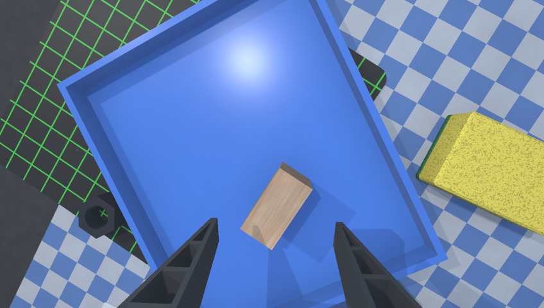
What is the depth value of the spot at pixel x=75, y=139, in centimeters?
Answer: 28.6 cm
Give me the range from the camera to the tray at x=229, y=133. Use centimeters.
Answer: 26.8 cm
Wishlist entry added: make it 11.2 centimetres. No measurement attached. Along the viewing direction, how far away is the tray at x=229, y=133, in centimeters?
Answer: 26.8 cm
